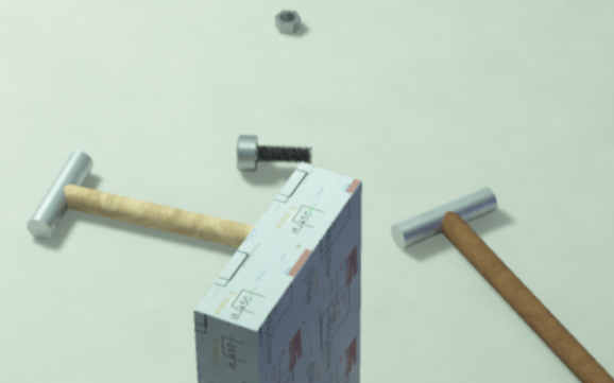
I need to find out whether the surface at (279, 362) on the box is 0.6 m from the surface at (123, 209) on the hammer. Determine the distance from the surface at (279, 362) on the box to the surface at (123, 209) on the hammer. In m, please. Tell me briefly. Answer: I'd say 0.48 m.
